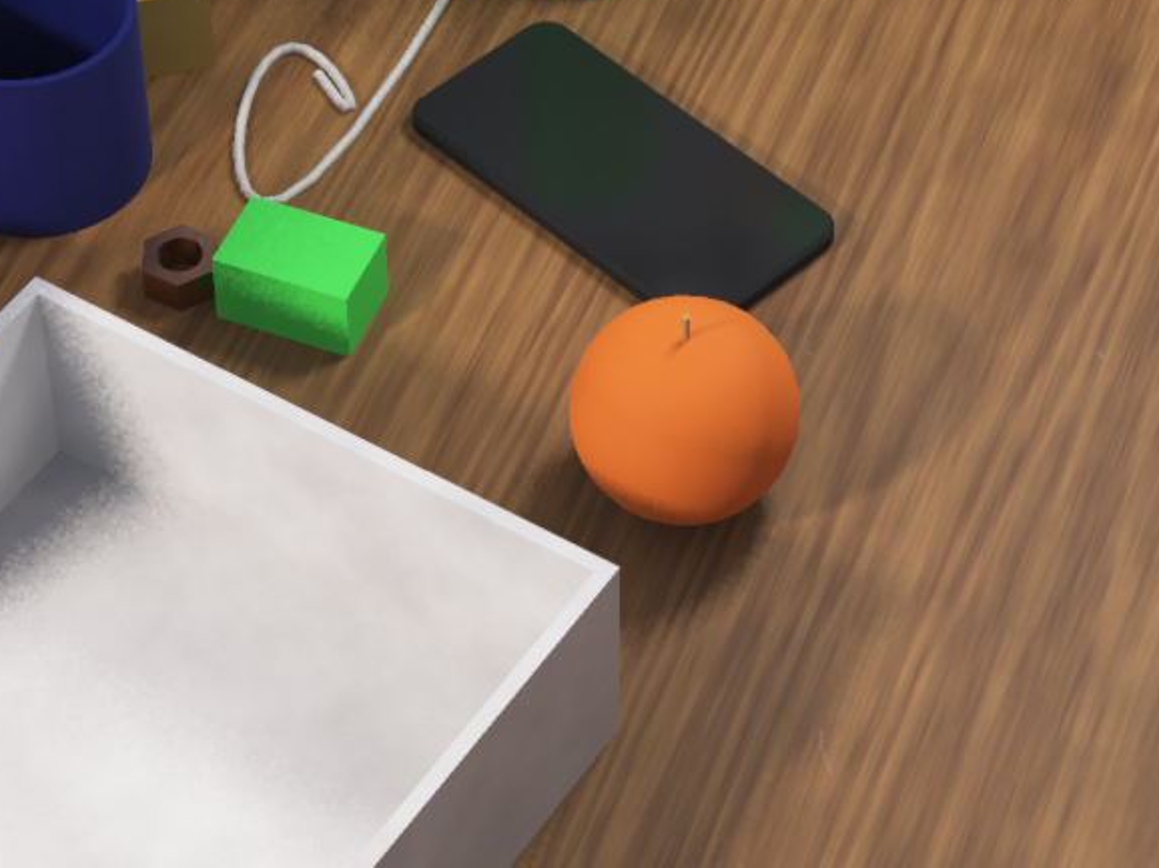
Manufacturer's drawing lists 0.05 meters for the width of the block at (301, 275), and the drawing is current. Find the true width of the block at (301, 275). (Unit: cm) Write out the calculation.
True span ≈ 5.0 cm (your figure)
There's nothing to calculate: the width is 5.0 cm.
